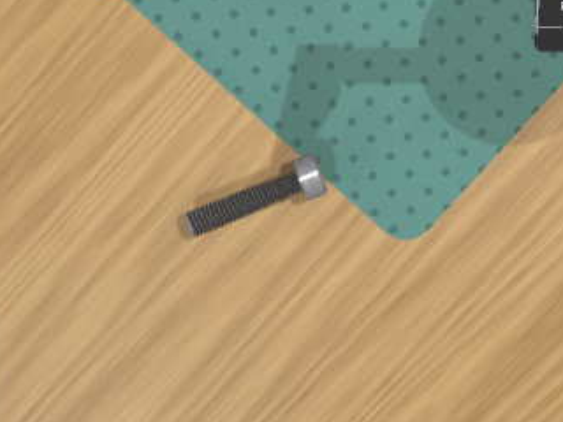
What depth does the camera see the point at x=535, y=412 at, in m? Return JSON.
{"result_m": 0.271}
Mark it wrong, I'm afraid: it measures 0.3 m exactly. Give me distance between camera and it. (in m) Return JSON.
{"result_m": 0.3}
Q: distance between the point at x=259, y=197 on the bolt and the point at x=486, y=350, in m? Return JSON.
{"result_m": 0.114}
